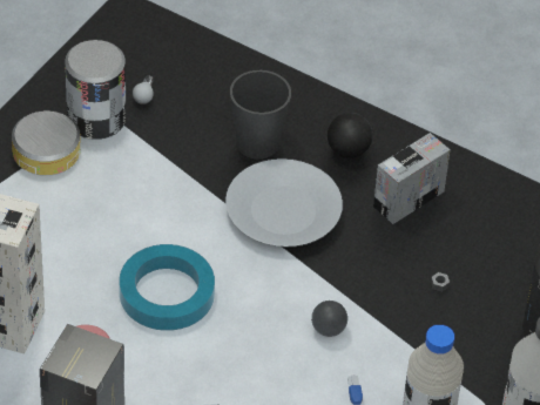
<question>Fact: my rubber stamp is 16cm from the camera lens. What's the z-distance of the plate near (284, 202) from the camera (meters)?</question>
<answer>Approx. 2.86 m</answer>
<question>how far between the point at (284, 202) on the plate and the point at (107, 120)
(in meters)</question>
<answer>Approx. 0.25 m</answer>
